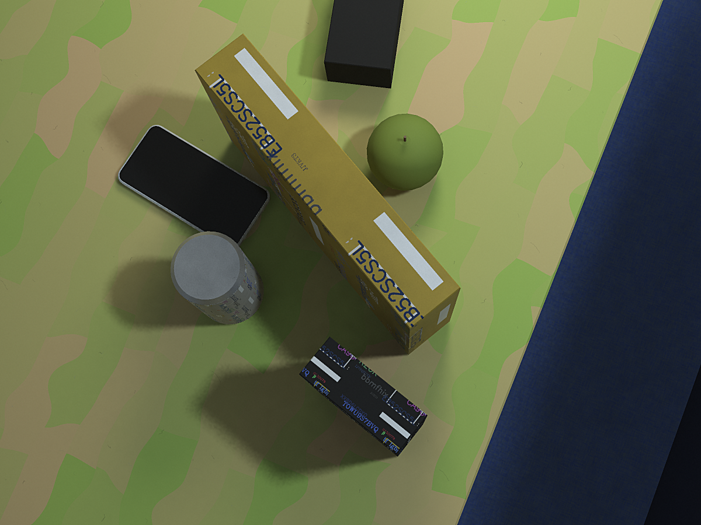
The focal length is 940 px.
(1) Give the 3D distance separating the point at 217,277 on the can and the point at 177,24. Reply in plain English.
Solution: ~13.1 in
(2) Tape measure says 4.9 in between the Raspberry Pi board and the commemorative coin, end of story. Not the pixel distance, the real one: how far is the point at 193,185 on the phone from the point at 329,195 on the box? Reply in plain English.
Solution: I get 9.3 in.
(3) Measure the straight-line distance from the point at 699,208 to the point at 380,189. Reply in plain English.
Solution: The distance is about 39.8 in.
